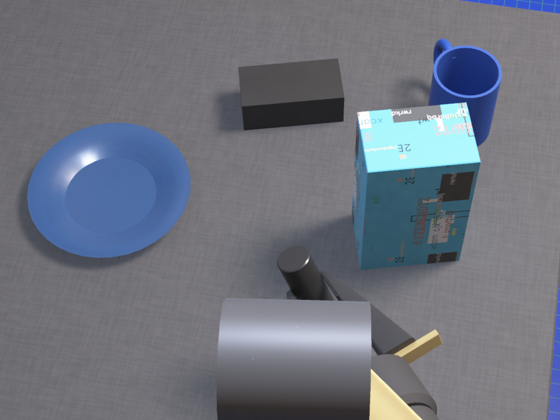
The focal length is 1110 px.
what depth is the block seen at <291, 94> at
116.1 cm.
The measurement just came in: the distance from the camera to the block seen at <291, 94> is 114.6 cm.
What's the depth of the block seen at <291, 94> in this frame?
114.6 cm.
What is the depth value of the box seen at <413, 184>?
96 cm.
